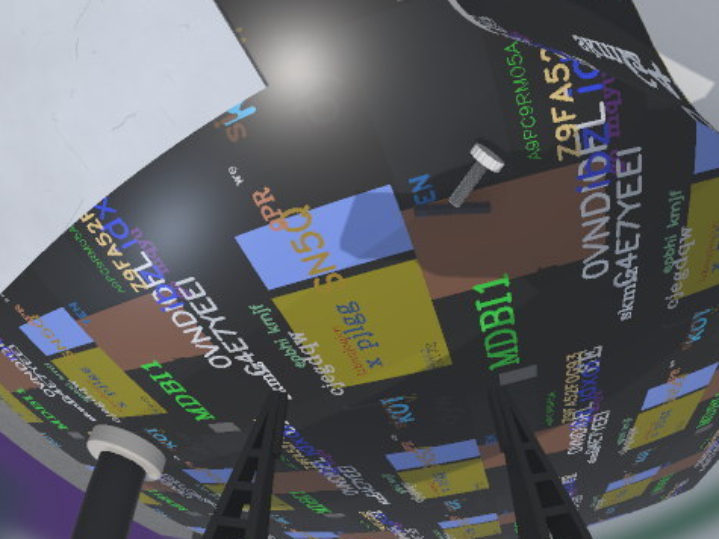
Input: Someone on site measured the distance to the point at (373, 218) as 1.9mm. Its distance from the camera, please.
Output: Roughly 183mm. The 1.9mm figure must have the wrong number or unit.
